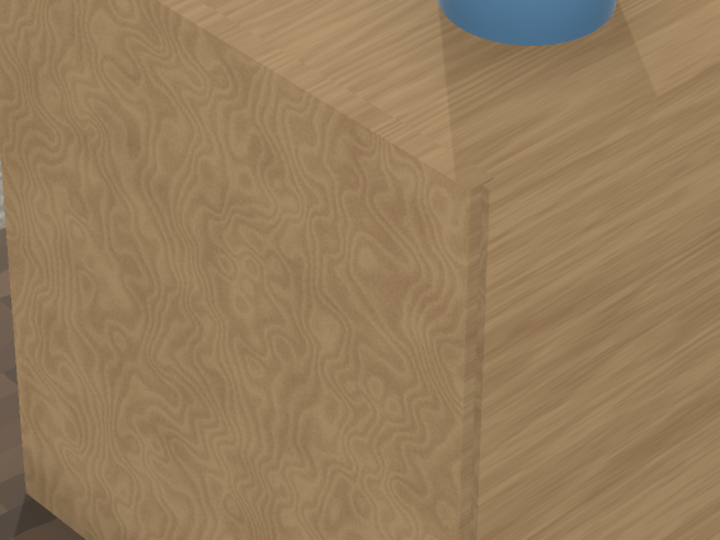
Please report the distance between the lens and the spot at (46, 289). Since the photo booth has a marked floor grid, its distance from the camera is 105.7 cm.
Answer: From what you told me, 105.7 cm.
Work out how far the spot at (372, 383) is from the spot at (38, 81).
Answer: Straight line: 16 cm.
